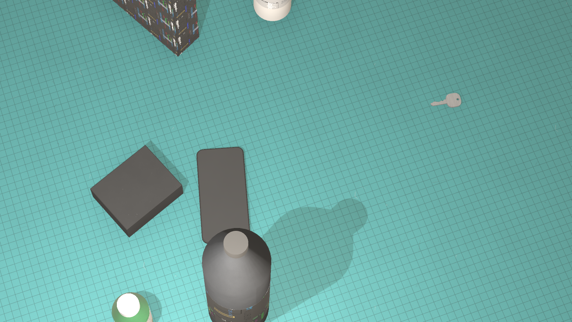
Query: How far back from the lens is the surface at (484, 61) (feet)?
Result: 6.2
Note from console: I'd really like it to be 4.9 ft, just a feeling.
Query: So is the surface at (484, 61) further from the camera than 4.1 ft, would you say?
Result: Yep
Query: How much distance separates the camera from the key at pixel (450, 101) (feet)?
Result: 6.1
